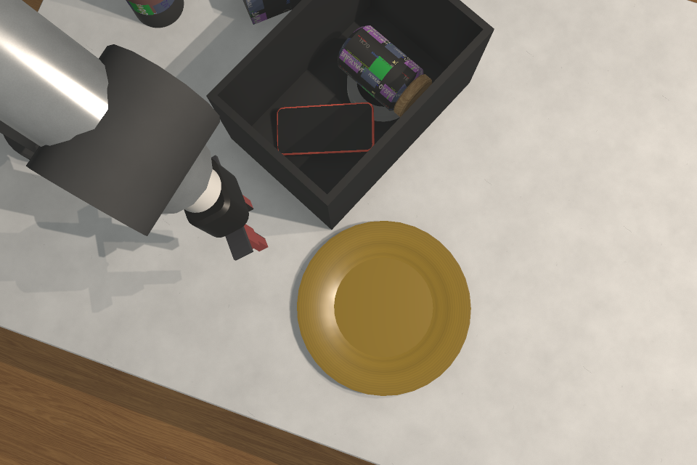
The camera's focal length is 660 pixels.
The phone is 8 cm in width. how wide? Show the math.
Real size = 8.0 cm (your figure)
No estimate is needed, so the answer is 8.0 cm.
